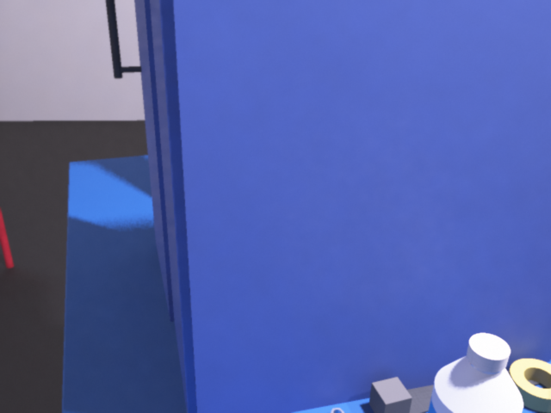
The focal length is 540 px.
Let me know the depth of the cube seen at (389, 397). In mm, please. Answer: about 538 millimetres
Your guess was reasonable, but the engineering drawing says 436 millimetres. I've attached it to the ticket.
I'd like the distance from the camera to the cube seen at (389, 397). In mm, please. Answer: 436 millimetres
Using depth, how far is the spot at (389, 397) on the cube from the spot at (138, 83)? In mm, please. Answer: about 3026 millimetres
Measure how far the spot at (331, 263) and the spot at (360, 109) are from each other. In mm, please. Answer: about 116 millimetres
